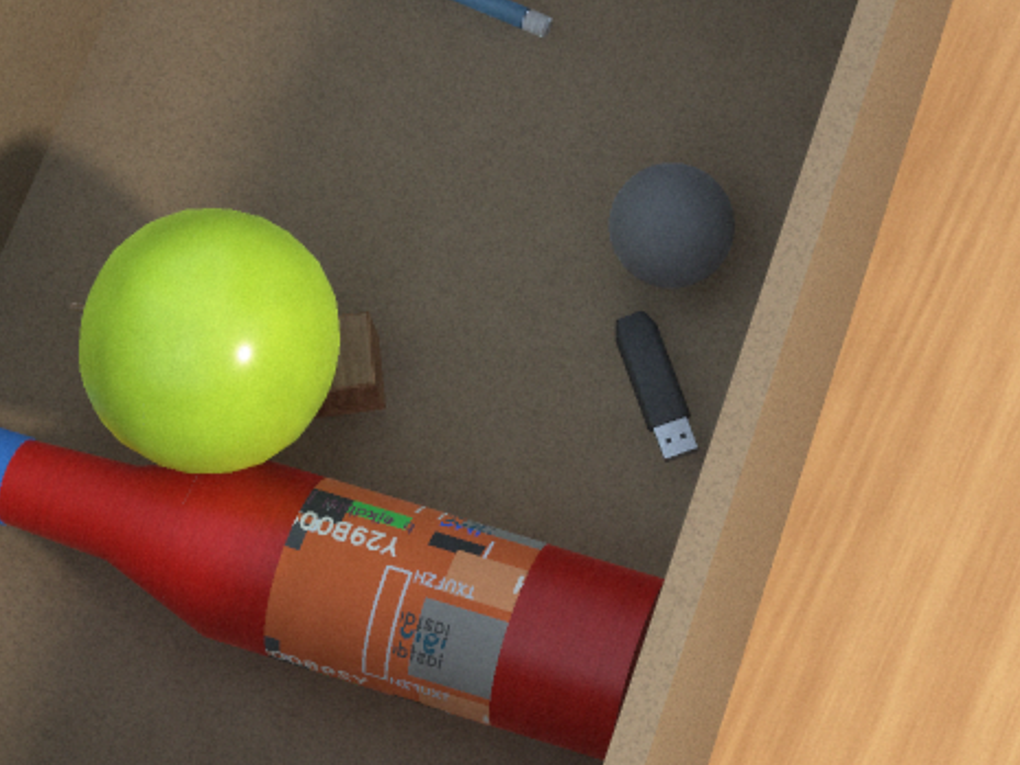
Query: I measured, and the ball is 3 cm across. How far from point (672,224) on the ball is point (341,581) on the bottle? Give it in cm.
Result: 11.9 cm
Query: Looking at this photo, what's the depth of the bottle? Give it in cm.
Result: 65.3 cm
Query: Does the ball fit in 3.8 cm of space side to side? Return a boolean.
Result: true
